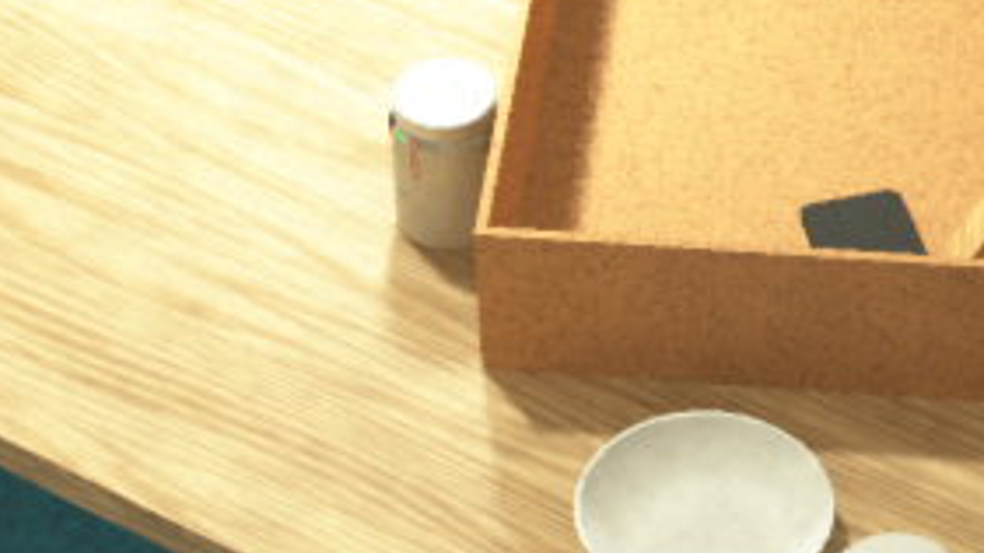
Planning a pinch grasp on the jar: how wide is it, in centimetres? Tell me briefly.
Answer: It measures about 6 cm.
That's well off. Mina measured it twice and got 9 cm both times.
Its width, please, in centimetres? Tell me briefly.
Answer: The answer is 9 cm.
